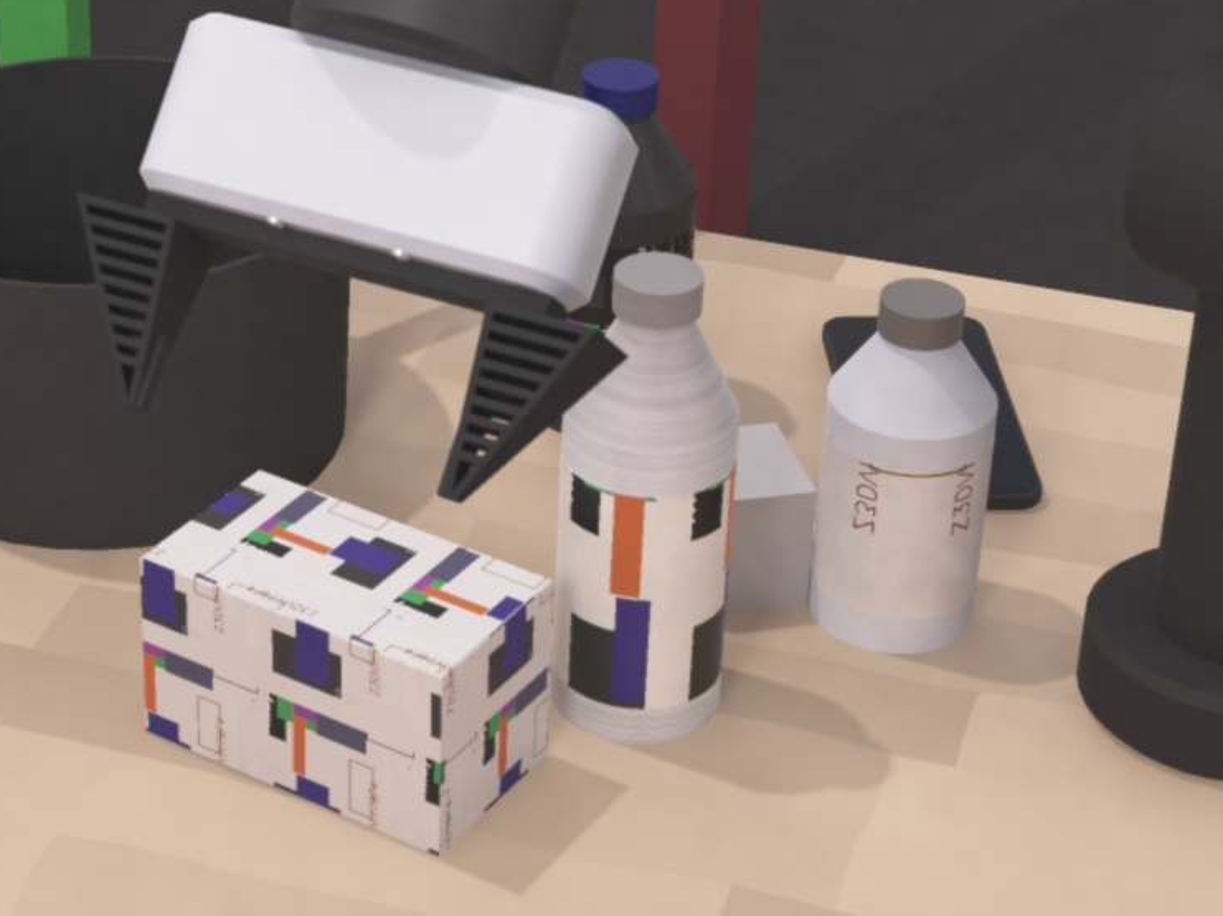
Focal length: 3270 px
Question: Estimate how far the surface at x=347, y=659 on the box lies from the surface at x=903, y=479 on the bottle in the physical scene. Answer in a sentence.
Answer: The 3D distance between the surface at x=903, y=479 on the bottle and the surface at x=347, y=659 on the box comes to 21.9 cm.

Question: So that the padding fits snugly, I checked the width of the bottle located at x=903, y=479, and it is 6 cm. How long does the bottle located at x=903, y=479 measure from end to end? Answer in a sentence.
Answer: The true length of the bottle located at x=903, y=479, not its pixel size, is 13.9 cm.

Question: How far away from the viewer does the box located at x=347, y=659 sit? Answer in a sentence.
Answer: The distance between the lens and the box located at x=347, y=659 is 107.7 cm.

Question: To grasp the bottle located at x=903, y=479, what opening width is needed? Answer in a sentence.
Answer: The span of the bottle located at x=903, y=479 from edge to edge is 6 cm.

